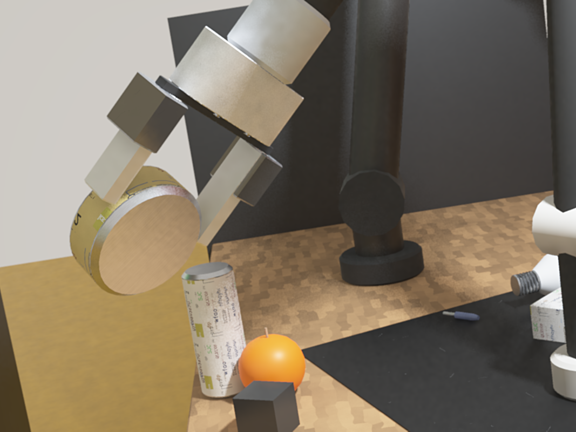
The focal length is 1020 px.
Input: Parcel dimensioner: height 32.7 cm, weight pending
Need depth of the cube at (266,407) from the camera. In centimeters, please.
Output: 91.5 cm
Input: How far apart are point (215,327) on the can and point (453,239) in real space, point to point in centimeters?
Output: 61 cm
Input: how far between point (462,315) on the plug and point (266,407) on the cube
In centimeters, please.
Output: 33.9 cm
